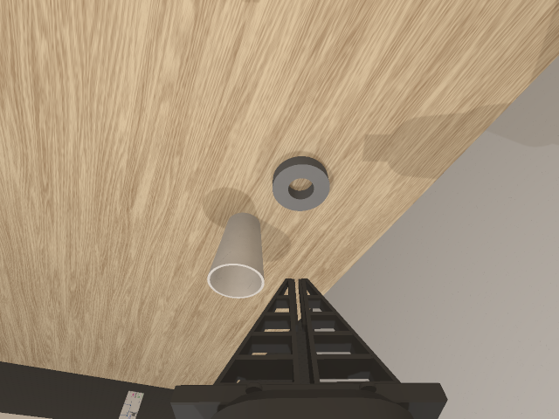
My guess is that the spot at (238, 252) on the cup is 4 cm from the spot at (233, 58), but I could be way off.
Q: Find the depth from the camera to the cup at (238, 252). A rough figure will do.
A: Estimated at 34 cm.
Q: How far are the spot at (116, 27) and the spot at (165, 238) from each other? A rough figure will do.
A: About 28 cm.
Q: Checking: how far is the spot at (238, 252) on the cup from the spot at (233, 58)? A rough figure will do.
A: Estimated: 21 cm.
